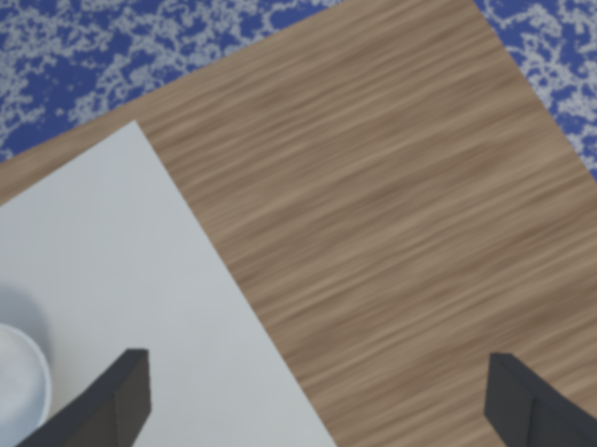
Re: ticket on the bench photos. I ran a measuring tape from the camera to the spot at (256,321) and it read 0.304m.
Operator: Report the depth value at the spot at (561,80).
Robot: 1.319m
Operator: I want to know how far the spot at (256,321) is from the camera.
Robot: 0.304m
